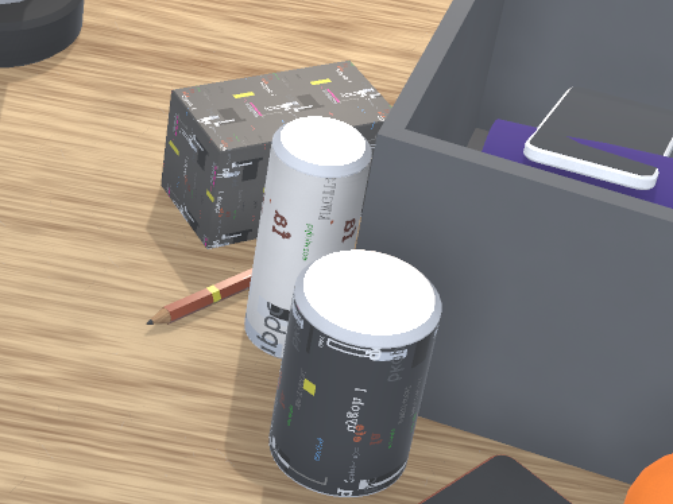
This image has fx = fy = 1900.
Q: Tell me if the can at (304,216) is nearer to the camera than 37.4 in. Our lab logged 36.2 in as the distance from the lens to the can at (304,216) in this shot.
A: yes
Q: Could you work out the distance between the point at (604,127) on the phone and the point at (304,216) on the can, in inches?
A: I get 7.9 in.
